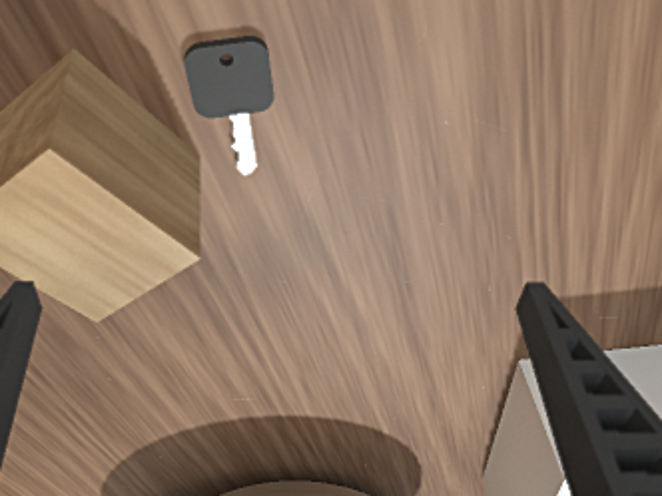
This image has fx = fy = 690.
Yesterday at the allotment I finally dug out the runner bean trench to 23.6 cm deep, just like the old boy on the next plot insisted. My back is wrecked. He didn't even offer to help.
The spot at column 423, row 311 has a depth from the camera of 29.6 cm.
